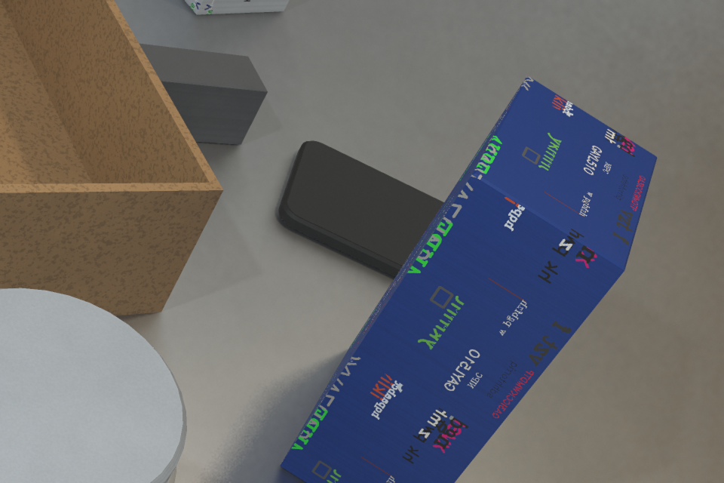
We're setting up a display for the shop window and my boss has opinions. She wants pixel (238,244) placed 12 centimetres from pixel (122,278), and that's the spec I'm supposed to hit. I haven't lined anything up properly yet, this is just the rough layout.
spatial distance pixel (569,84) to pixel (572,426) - 35.4 centimetres
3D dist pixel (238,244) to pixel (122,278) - 9.9 centimetres
